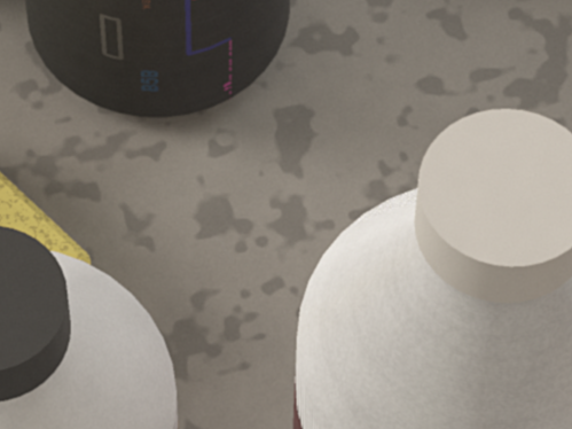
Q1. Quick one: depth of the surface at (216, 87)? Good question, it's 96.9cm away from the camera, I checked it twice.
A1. 96.9cm

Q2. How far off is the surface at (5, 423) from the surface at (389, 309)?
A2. 10.9cm

